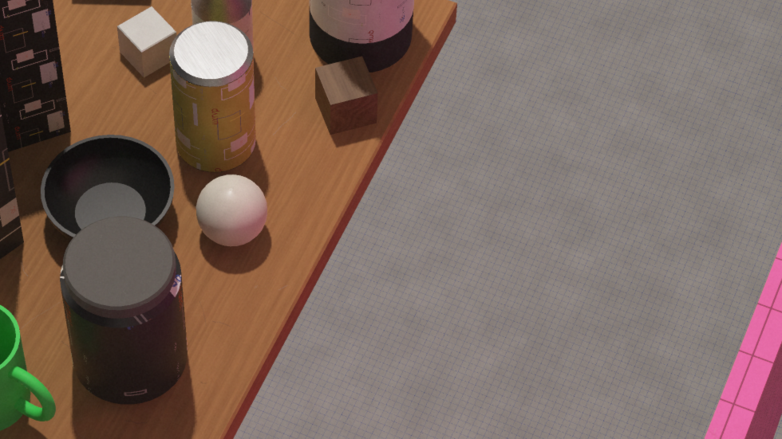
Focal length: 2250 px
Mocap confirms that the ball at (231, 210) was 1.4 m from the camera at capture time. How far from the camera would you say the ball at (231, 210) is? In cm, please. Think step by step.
Depth = 140.0 cm (given)
So the depth is 140.0 cm.
